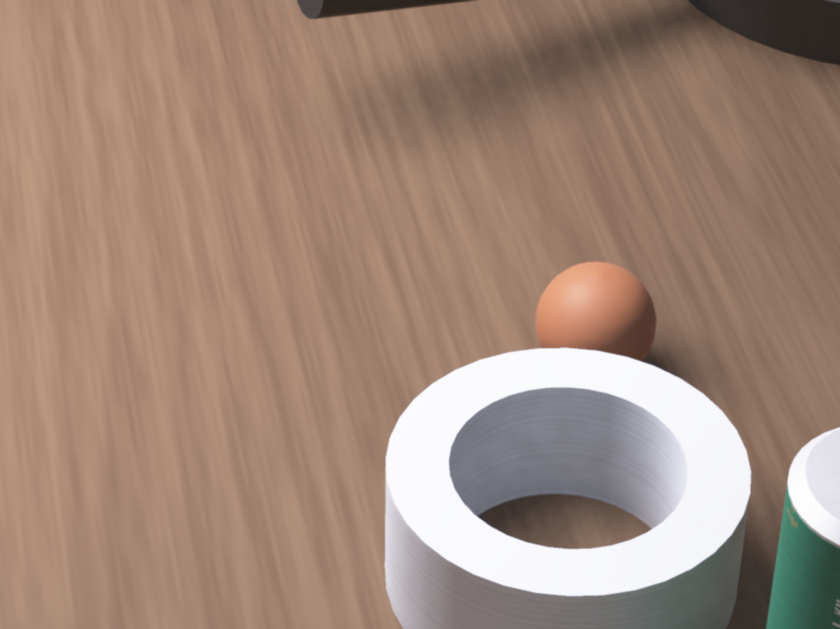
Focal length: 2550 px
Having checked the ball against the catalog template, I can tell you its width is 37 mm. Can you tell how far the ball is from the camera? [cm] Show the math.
True span = 3.7 cm (as stated)
Endpoints: (539, 300), (655, 316)
Apparent span = sqrt((655 - 539)^2 + (316 - 300)^2) = 117 px
Depth = focal length * true span / apparent span = 2550 * 3.7 / 117 = 80.6 cm
